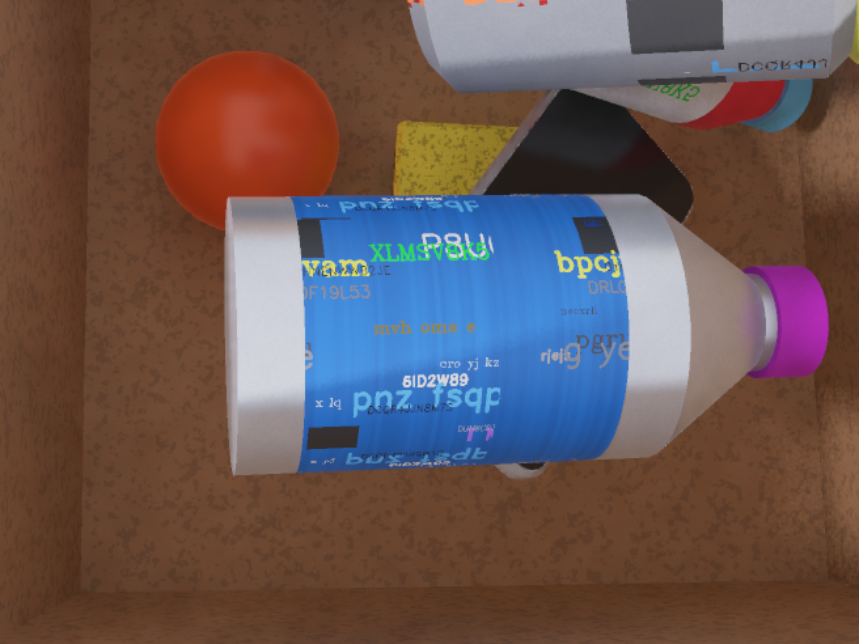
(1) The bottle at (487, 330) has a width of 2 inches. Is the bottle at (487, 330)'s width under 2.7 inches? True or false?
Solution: true
